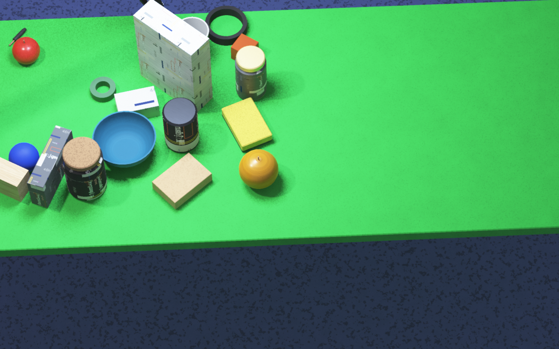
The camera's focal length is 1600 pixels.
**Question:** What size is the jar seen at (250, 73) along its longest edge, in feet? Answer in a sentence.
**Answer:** The true length of the jar seen at (250, 73), not its pixel size, is 0.4 ft.

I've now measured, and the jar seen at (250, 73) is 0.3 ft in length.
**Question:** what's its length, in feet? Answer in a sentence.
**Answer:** The span of the jar seen at (250, 73) along its longest direction is 0.3 ft.

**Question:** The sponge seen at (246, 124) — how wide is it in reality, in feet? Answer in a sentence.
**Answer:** In reality, the sponge seen at (246, 124) is 0.2 ft wide.

